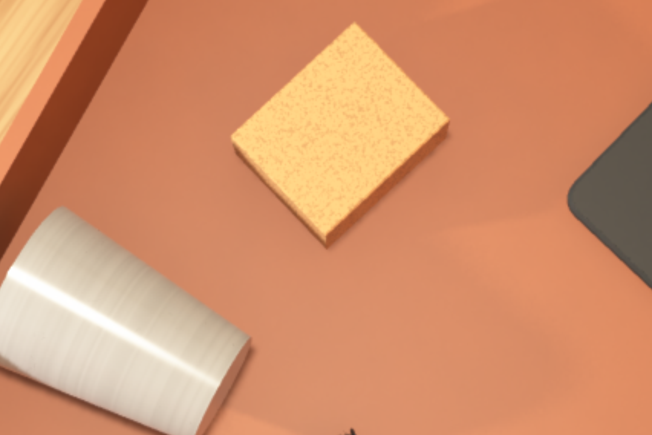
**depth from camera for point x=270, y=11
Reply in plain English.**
Estimated at 93 centimetres.

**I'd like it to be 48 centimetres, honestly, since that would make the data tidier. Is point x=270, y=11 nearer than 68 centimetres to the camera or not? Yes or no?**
No.

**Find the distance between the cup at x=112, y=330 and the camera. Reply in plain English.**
Maybe 84 centimetres.

